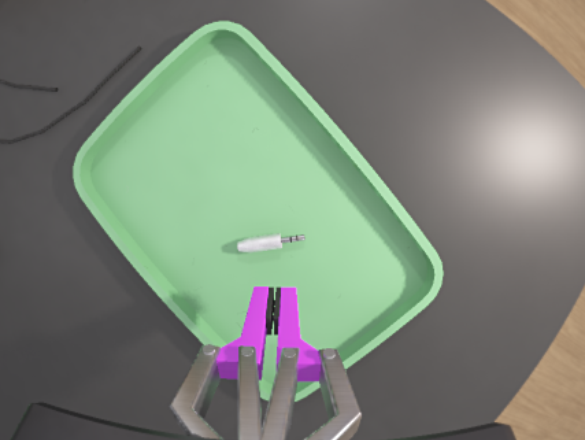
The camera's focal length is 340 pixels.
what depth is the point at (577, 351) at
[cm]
about 95 centimetres
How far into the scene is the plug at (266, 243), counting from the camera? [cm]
about 19.1 centimetres
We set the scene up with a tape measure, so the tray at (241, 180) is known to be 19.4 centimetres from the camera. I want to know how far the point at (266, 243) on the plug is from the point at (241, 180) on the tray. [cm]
about 3.9 centimetres
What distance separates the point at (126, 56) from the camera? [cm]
about 18.8 centimetres
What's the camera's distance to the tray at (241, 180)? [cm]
19.4 centimetres
